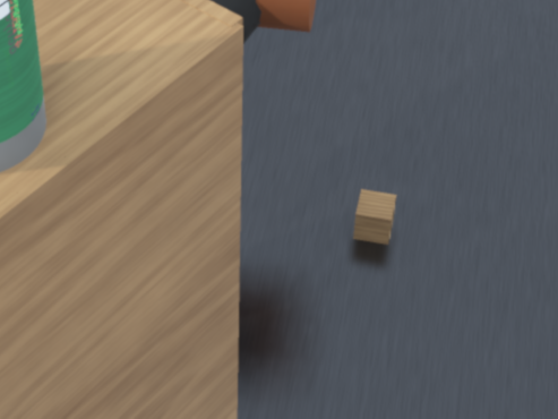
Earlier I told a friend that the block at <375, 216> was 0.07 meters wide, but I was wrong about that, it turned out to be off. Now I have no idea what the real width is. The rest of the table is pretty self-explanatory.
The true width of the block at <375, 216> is 0.03 meters.
